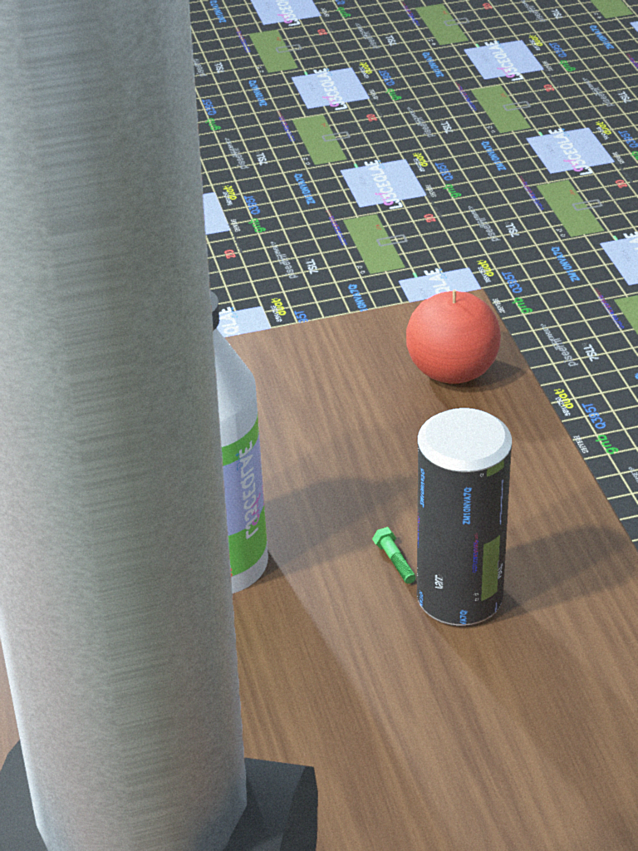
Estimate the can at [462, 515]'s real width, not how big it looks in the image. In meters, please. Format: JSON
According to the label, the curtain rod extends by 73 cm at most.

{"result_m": 0.052}

